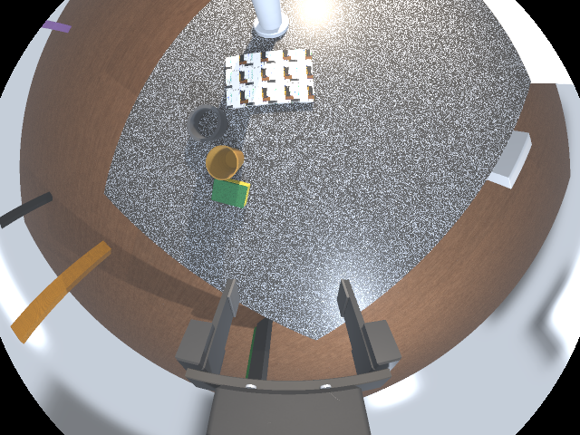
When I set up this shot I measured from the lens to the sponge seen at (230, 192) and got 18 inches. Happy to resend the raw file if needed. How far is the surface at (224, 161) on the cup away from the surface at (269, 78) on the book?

about 9.1 inches

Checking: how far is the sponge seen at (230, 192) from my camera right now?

18 inches

